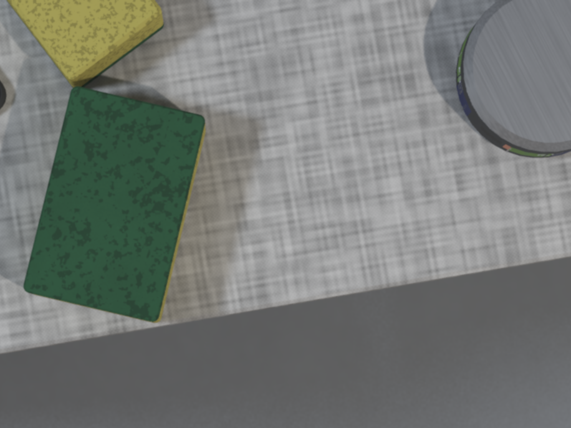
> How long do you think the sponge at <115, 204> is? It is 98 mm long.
98 mm
